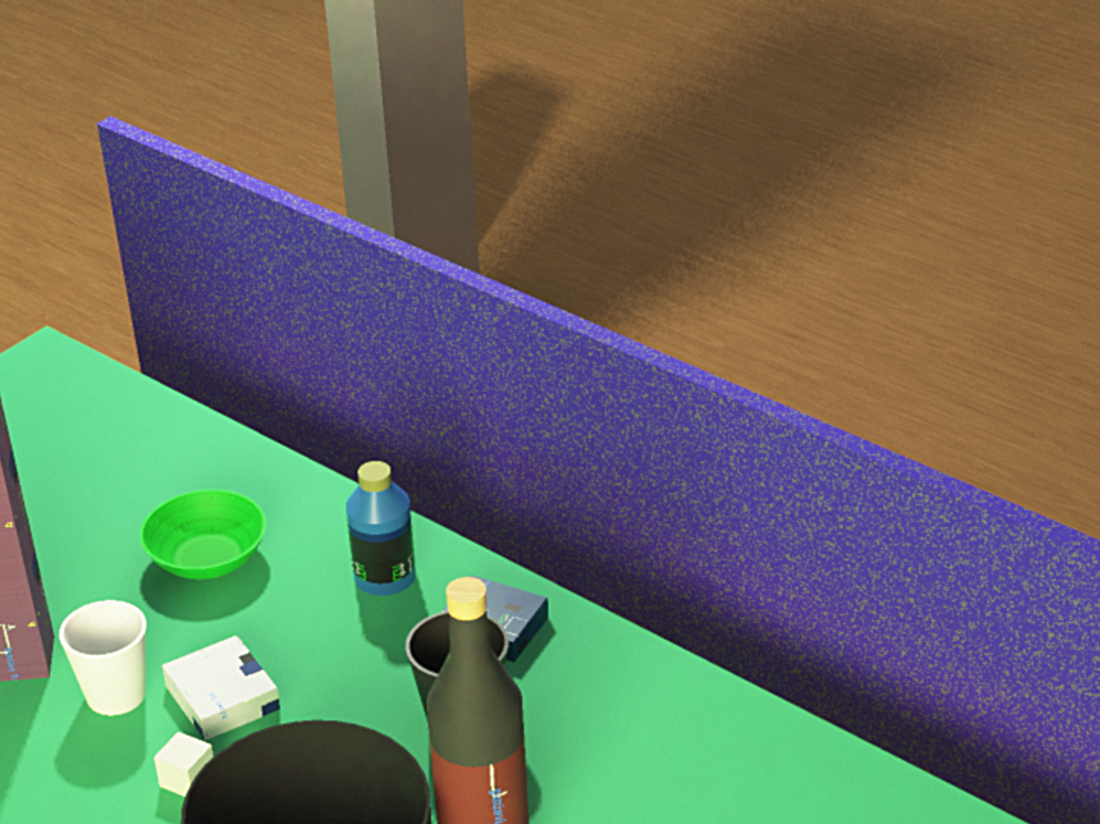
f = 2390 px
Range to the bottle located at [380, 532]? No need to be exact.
223 centimeters
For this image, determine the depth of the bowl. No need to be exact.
236 centimeters
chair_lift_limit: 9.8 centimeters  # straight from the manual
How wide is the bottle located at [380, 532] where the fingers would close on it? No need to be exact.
6 centimeters
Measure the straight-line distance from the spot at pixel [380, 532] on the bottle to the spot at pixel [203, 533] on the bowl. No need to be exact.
22 centimeters
